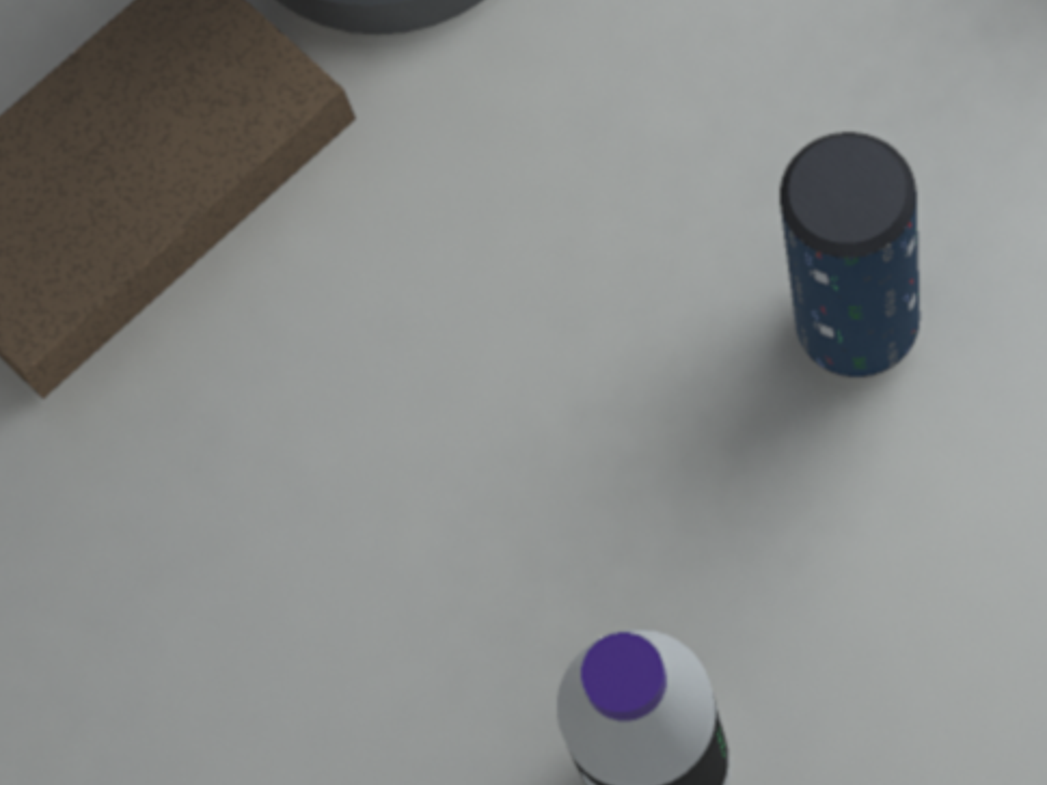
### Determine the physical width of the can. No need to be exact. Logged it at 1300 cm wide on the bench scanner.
About 5 cm, going by the photo. Is 1300 cm a typo?

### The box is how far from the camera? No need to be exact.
The box sits about 128 cm away.

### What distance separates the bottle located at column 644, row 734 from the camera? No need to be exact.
The depth is 111 cm.

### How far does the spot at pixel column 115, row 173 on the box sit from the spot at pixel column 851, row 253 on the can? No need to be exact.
~34 cm

